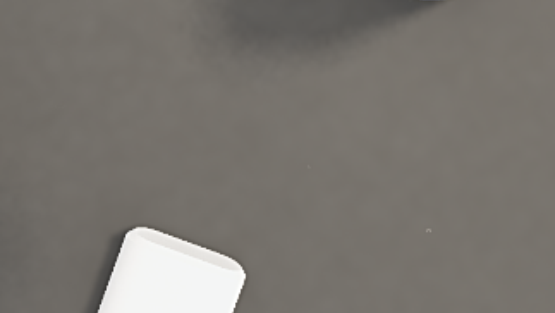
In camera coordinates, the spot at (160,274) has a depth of 0.157 m.
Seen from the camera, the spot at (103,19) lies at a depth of 0.165 m.
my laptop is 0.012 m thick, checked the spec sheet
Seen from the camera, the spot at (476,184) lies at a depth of 0.185 m.
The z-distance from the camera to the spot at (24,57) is 0.163 m.
